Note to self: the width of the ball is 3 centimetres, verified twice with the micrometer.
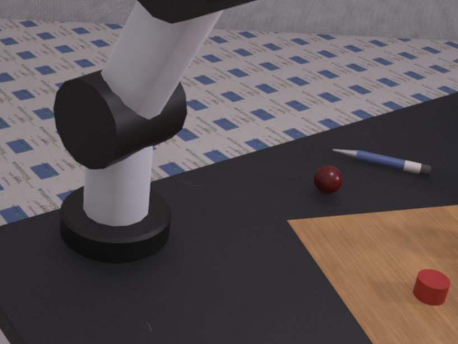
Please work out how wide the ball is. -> 3 centimetres
